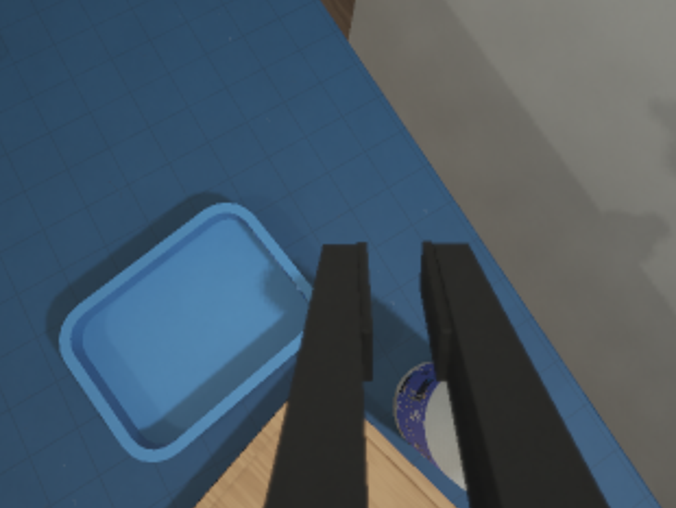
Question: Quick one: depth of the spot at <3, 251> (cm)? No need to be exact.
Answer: 45 cm

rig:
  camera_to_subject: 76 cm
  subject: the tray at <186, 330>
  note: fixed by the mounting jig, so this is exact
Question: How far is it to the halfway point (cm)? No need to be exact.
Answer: 38 cm

